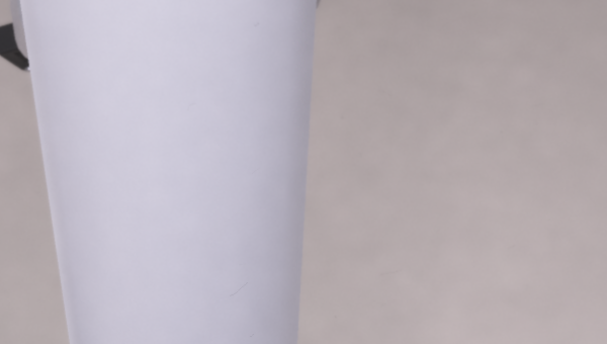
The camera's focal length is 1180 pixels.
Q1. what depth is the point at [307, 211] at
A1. 95.2 cm

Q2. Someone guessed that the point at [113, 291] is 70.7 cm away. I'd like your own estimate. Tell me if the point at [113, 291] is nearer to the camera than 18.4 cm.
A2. No

